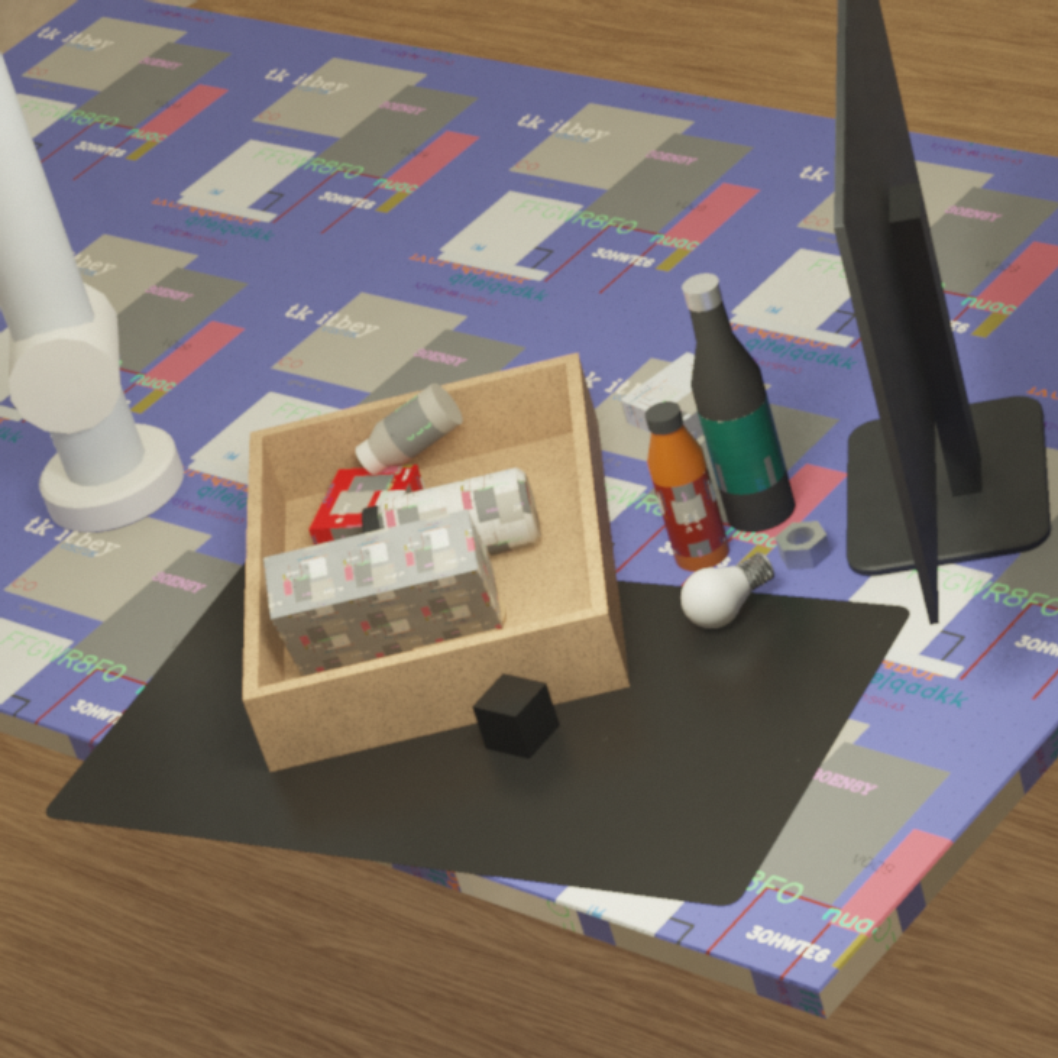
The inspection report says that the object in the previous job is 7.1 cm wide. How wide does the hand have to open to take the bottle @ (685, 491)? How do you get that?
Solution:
Depth ≈ 310.4 cm
Edges: (655, 493), (710, 478)
Apparent size = sqrt((710 - 655)^2 + (493 - 478)^2) = 57 px
Focal length ≈ 3770 px
True size = depth * apparent size / focal length = 310.4 * 57 / 3770 = 4.7 cm
